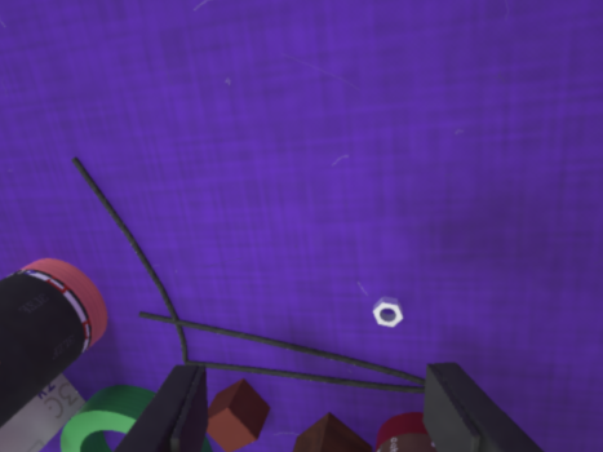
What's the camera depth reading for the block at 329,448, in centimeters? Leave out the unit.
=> 23.5
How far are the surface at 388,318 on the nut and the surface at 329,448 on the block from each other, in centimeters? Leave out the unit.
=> 8.3
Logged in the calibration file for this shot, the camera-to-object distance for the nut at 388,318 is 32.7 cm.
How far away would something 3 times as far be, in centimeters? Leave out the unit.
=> 98.1
